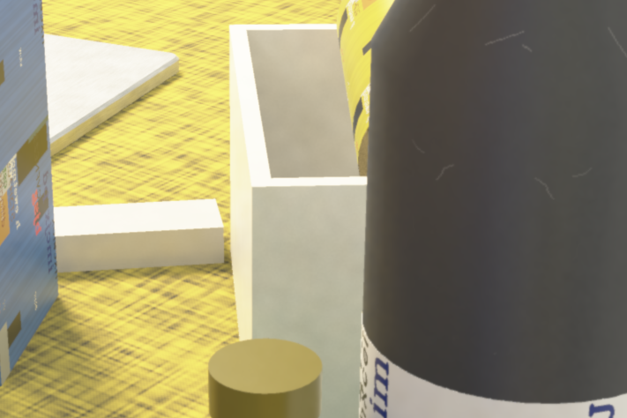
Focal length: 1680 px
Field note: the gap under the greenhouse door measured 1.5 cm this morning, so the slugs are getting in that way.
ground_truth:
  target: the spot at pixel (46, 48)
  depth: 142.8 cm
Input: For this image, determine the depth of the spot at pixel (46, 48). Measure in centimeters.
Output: 142.8
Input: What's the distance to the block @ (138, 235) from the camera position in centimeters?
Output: 106.4
